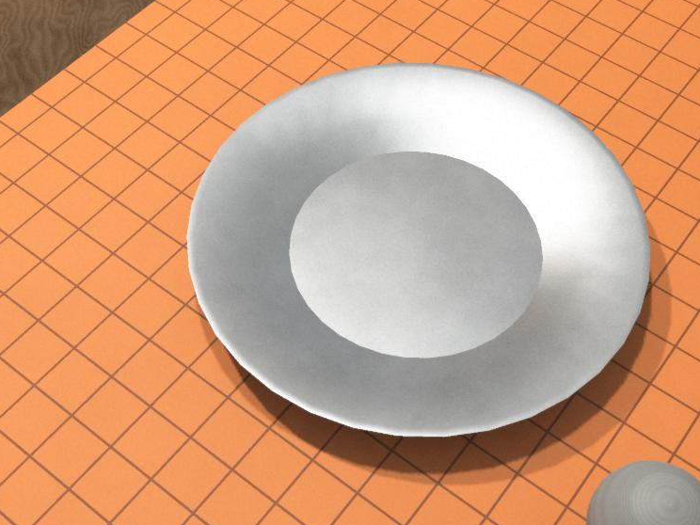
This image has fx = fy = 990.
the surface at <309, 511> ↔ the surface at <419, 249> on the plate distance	4.7 inches
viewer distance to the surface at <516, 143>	17.1 inches
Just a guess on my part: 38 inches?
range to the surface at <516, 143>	17.1 inches
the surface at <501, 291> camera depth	15.7 inches
